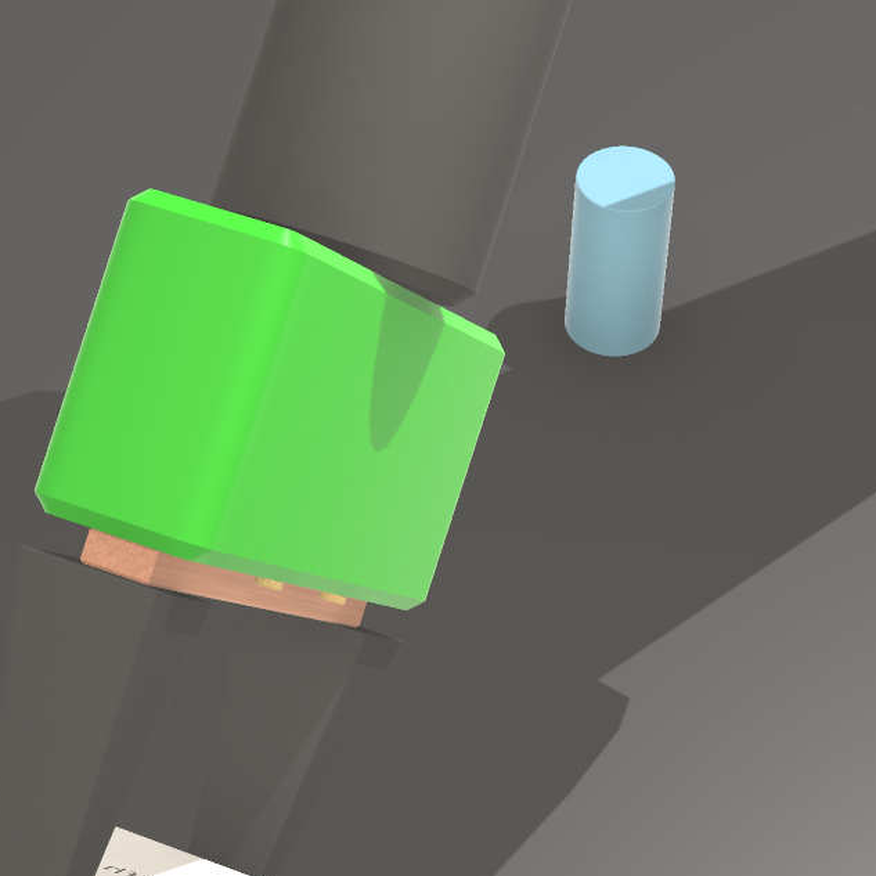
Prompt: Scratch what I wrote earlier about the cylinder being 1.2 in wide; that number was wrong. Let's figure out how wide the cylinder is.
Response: 1 in or so.

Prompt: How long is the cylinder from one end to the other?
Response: close to 2.3 in

